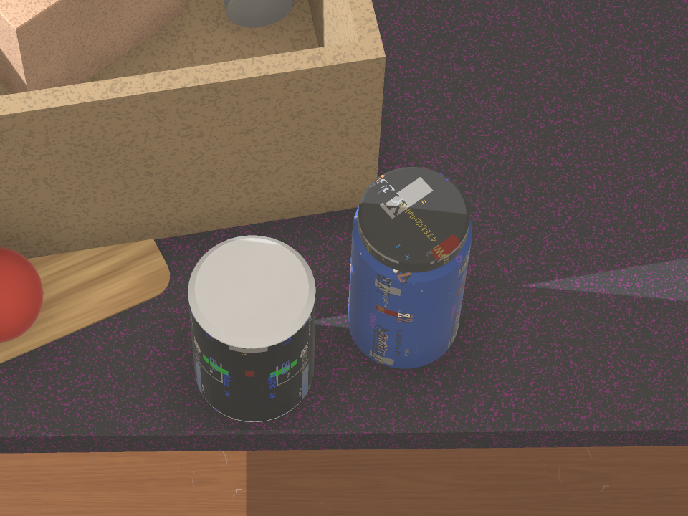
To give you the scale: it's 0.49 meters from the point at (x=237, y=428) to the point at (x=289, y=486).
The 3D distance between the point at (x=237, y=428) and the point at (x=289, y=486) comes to 0.49 meters.
